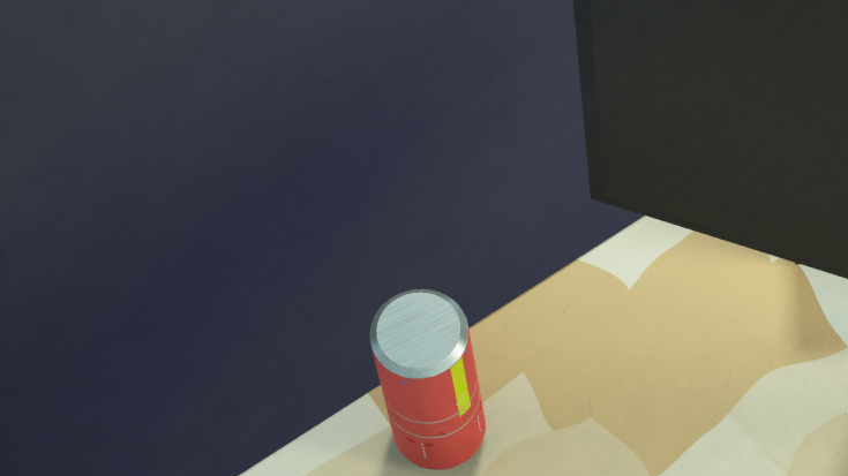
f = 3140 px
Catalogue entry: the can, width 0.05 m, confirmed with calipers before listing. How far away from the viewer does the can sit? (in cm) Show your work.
Physical size = 5.0 cm (as stated)
Endpoints: (382, 390), (476, 368)
Apparent size = sqrt((476 - 382)^2 + (390 - 368)^2) = 97 px
Distance = focal length * physical size / apparent size = 3140 * 5.0 / 97 = 161.9 cm
